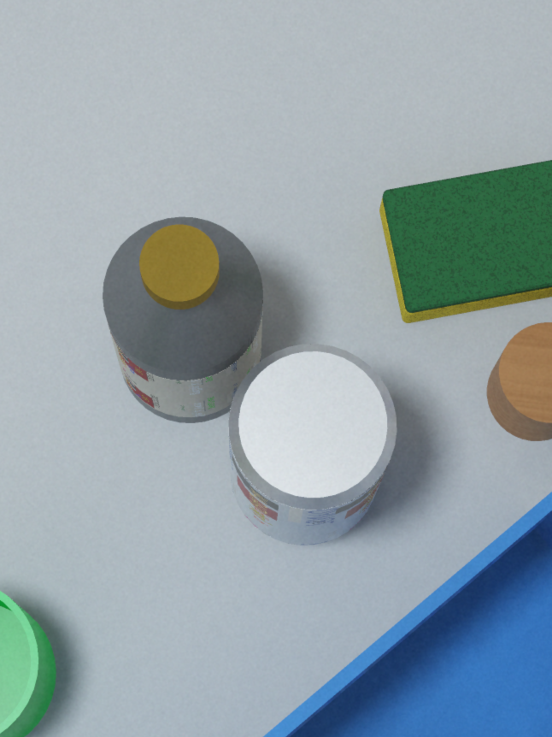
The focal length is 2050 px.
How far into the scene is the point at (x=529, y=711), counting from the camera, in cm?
around 89.4 centimeters
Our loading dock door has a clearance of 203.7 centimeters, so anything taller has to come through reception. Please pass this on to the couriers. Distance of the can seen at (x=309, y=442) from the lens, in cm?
around 79.7 centimeters
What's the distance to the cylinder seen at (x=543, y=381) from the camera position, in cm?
around 88.1 centimeters
